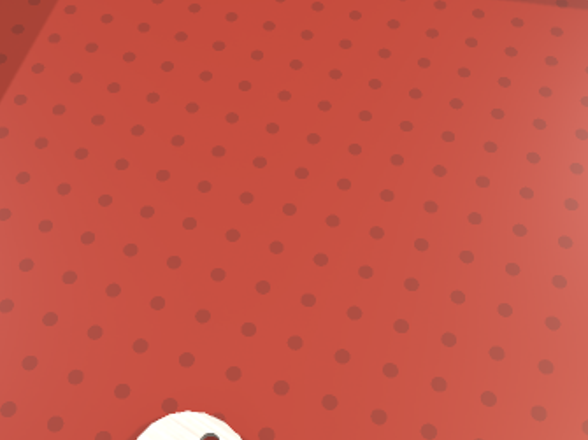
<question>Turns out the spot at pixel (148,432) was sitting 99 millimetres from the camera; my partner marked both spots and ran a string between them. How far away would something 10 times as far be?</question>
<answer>990 millimetres.</answer>
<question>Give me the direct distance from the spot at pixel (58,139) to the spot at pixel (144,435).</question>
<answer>56 millimetres.</answer>
